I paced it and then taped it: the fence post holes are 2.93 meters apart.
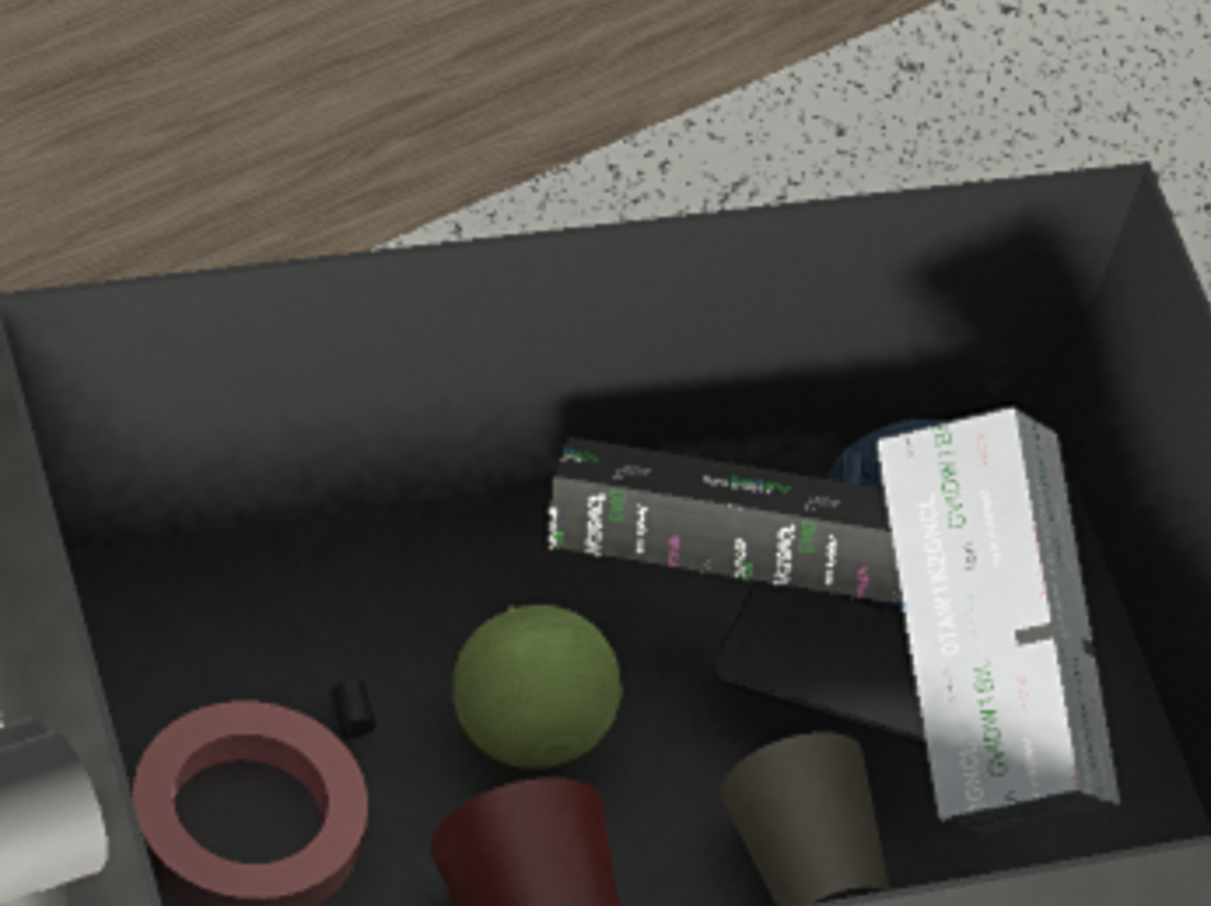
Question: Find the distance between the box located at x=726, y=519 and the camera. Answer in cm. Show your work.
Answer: Real size ≈ 5.3 cm
Edges: (722, 571), (739, 467)
Size in the image = √((739 - 722)² + (571 - 467)²) = 105 px
Focal length ≈ 4900 px
Depth = focal length · real size / size in the image = 4900 · 5.3 / 105 = 247.3 cm
